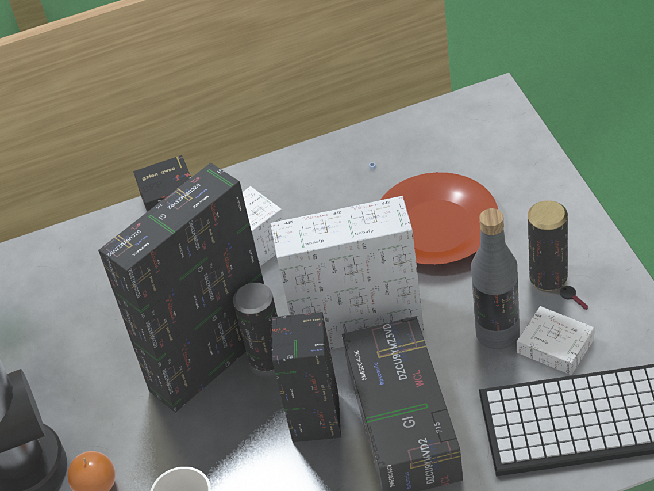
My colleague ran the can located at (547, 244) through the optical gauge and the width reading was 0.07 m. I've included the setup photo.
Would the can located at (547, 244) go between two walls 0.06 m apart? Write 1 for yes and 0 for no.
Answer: 0
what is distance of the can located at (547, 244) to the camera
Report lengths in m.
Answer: 2.62 m.
